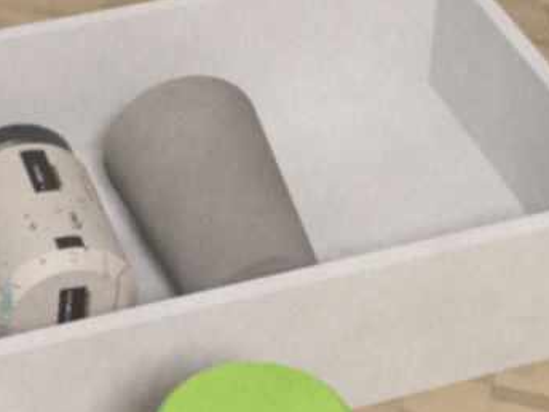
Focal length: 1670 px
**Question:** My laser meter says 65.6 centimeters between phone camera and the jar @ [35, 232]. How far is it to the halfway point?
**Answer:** 32.8 centimeters

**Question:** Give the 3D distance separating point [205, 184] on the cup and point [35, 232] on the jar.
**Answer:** 7.1 centimeters

